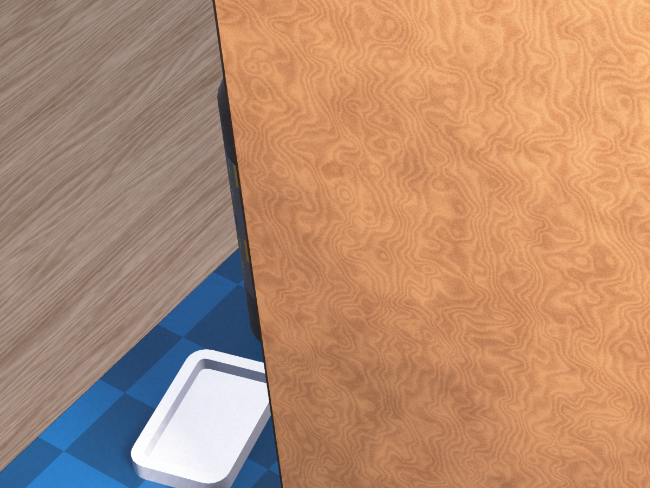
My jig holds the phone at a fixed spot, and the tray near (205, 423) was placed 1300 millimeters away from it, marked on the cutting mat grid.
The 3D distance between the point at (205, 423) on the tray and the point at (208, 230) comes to 1135 millimeters.
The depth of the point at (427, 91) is 862 millimeters.
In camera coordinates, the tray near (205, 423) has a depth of 1300 millimeters.
